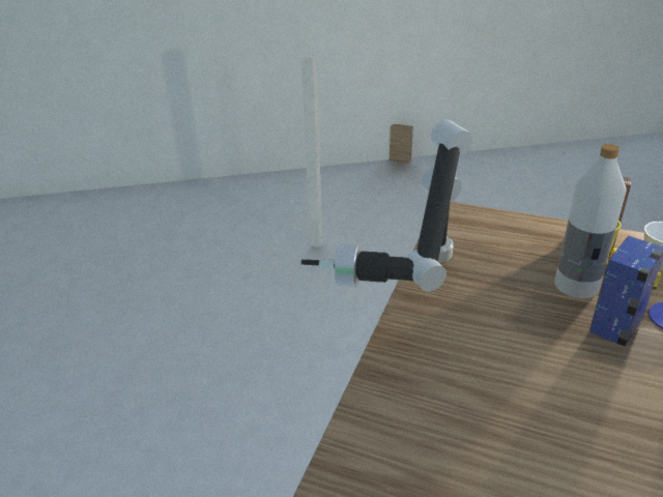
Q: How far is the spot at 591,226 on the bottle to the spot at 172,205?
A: 268.8 centimeters
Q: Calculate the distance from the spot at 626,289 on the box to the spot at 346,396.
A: 52.1 centimeters
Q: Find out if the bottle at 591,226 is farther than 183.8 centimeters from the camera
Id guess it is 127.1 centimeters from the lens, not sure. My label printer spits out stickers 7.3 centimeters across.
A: nope
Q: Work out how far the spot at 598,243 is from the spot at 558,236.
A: 26.5 centimeters
